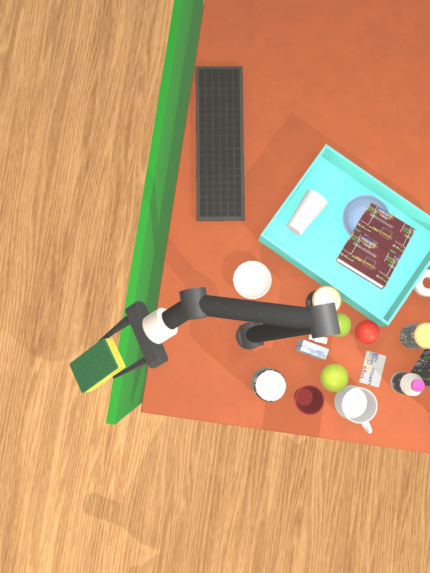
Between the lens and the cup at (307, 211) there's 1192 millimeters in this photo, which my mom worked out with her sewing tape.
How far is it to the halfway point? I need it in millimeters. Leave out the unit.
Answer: 596
